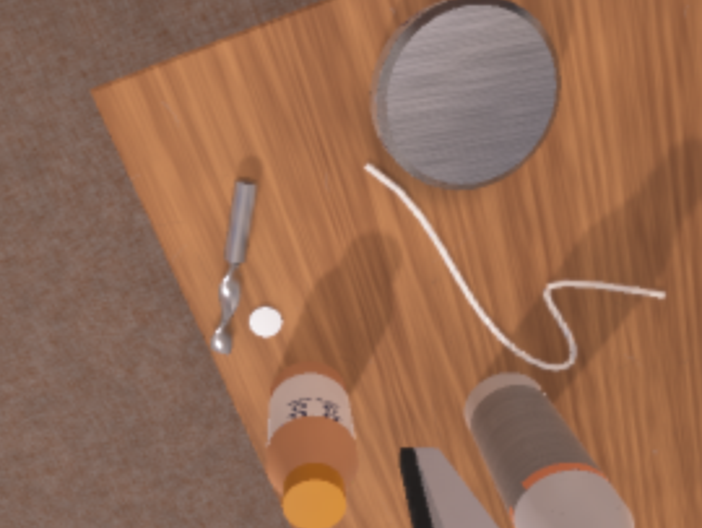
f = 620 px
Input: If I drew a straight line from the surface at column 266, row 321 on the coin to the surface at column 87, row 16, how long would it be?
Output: 34.7 inches.
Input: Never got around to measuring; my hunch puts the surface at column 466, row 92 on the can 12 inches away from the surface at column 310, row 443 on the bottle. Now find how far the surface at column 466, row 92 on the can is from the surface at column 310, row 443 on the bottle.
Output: 7.1 inches.
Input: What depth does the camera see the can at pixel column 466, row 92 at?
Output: 11.6 inches.
